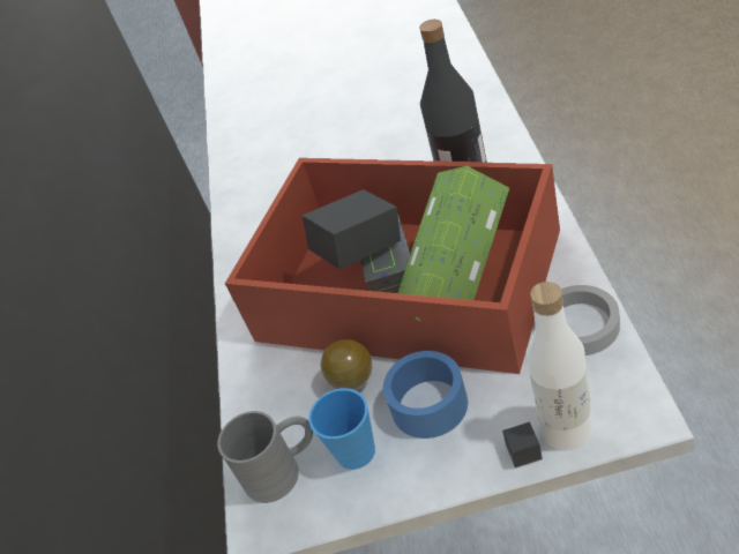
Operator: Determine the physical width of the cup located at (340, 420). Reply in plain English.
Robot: 3.7 in, roughly.
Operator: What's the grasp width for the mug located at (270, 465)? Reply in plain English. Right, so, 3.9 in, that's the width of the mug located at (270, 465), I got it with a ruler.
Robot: 3.9 in wide.
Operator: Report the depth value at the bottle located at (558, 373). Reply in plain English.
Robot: It's 35 in away.
